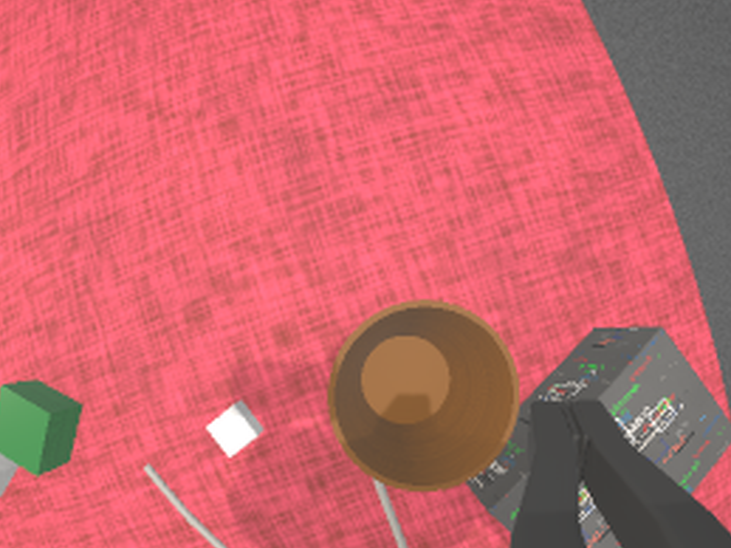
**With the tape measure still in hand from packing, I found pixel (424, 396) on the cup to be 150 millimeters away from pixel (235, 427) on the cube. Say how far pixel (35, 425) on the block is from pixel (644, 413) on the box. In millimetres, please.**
Between pixel (35, 425) on the block and pixel (644, 413) on the box, the distance is 453 millimeters.

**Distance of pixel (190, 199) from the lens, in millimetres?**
Relative to the camera, pixel (190, 199) sits at a depth of 412 millimeters.

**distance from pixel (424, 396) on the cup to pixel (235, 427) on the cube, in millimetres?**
The Euclidean distance from pixel (424, 396) on the cup to pixel (235, 427) on the cube measures 150 millimeters.

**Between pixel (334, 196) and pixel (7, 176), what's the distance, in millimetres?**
Pixel (334, 196) and pixel (7, 176) are 331 millimeters apart.

